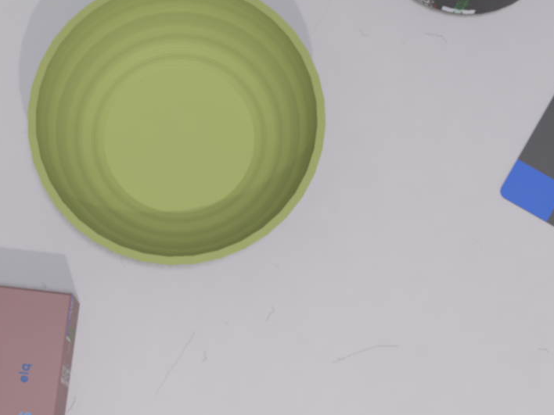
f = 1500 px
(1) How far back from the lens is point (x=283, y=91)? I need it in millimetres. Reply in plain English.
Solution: The depth is 563 mm.
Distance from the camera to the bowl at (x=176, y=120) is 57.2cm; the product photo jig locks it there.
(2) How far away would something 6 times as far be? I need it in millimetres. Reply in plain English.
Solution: It works out to 3432 mm.
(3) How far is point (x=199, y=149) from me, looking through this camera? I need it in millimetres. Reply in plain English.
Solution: The camera is 570 mm from point (x=199, y=149).
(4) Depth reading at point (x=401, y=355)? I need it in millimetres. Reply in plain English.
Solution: That's 561 mm.
